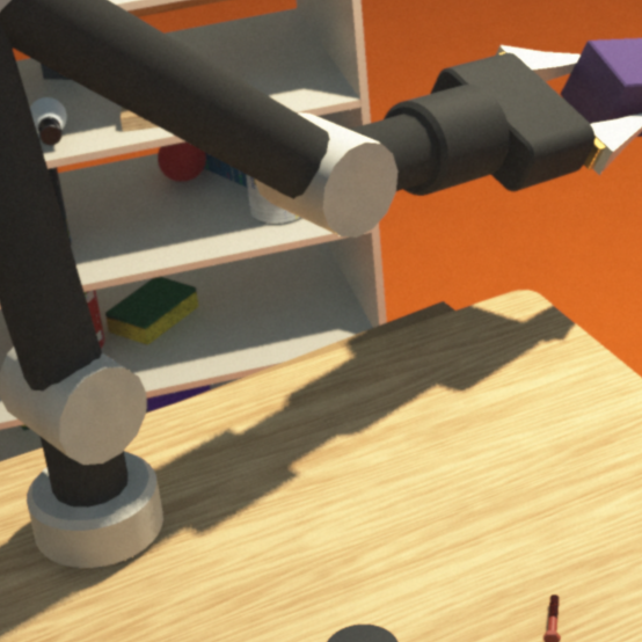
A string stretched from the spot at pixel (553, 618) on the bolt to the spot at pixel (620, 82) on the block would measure 40.2 cm.
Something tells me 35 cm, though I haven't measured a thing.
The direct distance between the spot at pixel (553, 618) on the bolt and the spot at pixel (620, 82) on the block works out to 40.2 cm.
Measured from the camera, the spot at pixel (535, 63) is 112.7 cm away.
